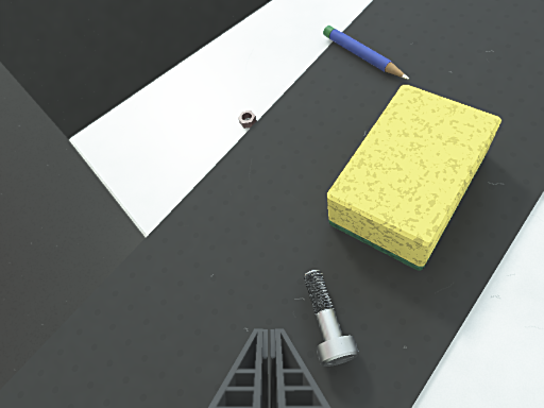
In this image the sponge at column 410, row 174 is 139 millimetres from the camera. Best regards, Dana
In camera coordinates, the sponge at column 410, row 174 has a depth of 139 millimetres.
